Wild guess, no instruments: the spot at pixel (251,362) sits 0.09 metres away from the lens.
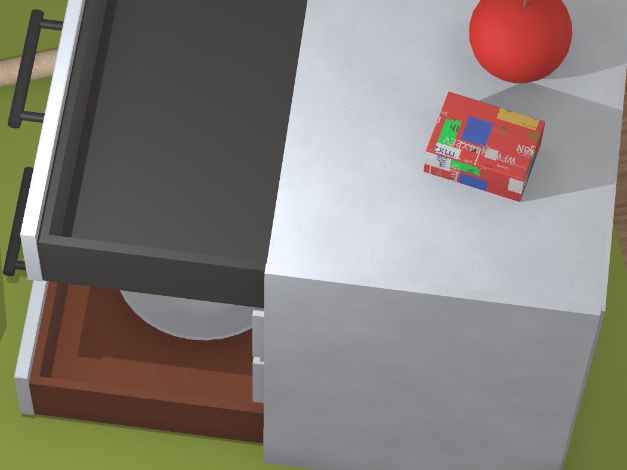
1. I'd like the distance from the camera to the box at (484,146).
Looks like 2.07 metres.
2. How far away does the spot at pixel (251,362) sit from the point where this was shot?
Approximately 2.43 metres.
